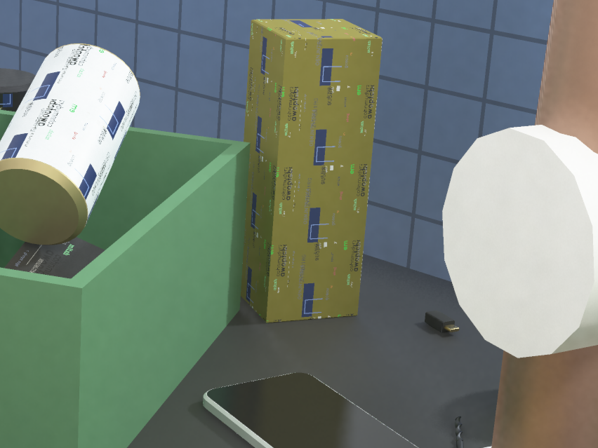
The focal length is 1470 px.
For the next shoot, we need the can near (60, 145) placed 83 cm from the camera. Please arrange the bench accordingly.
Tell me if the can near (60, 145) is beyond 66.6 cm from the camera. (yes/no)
yes
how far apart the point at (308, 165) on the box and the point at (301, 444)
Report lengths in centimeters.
22.8 cm
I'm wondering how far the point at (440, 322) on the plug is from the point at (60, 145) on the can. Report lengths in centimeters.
30.6 cm
